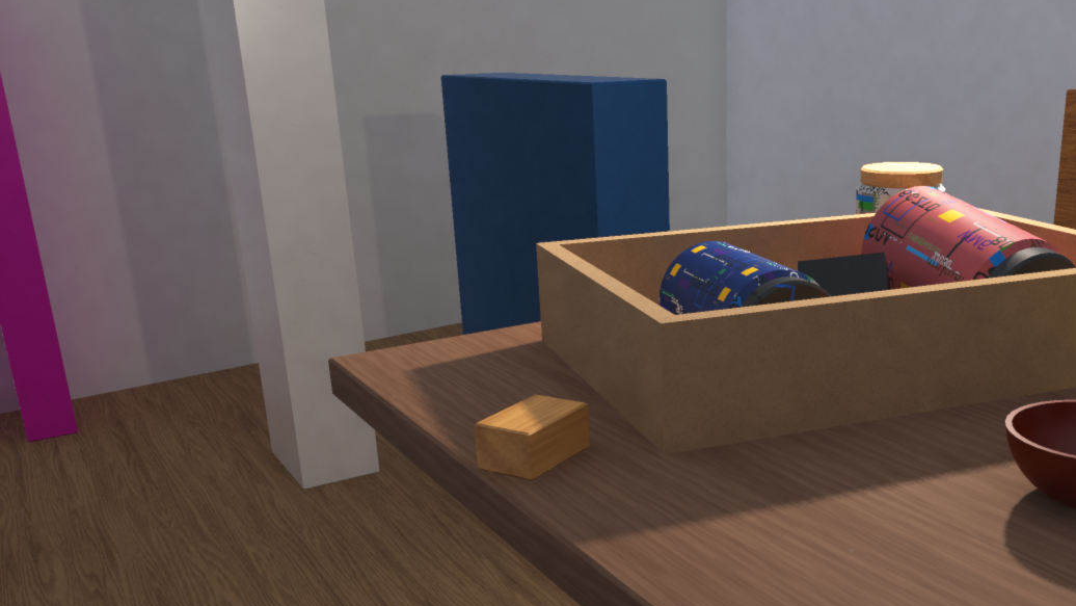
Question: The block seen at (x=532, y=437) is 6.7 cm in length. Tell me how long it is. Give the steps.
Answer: Real size = 6.7 cm (given)
So the length is 6.7 cm.
